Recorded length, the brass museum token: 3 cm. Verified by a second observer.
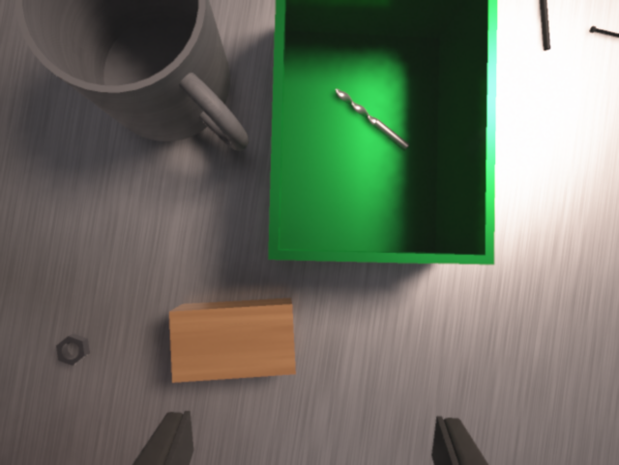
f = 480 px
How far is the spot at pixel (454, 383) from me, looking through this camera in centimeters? 31.6 cm
